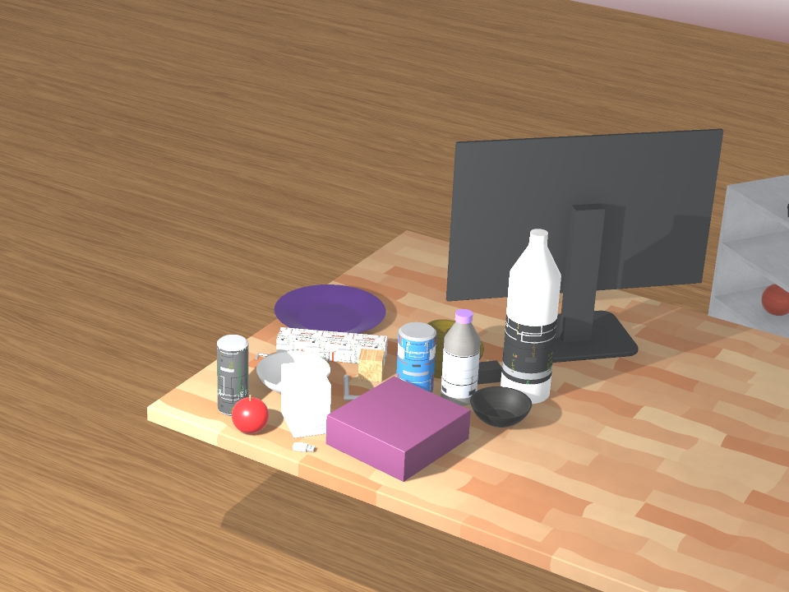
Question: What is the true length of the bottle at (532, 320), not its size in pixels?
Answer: ~0.3 m

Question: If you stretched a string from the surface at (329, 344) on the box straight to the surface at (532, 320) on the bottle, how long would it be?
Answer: ~0.39 m

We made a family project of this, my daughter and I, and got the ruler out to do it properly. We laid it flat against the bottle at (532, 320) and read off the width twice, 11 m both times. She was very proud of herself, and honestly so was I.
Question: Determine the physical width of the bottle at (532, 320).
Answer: 11 m can't be right. It looks like about 0.09 m.

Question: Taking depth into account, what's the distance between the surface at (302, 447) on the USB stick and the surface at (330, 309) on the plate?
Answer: ~0.5 m

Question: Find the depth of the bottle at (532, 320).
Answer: ~2.68 m

